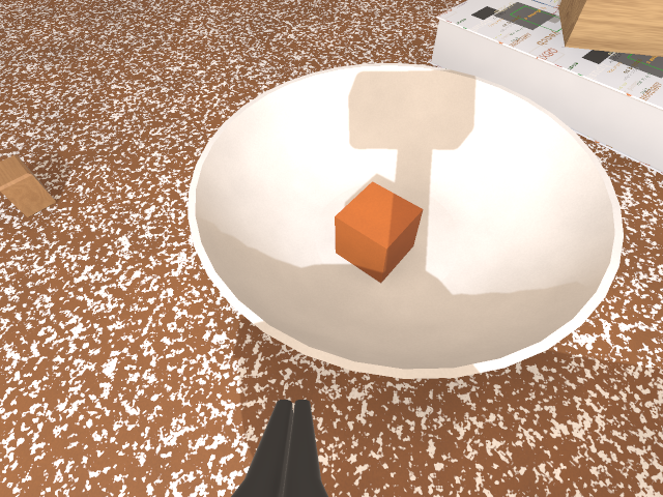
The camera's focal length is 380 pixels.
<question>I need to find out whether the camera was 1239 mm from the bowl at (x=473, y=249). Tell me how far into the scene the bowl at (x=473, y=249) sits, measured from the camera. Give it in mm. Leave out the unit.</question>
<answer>197</answer>
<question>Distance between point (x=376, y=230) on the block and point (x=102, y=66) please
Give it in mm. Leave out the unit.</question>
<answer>296</answer>
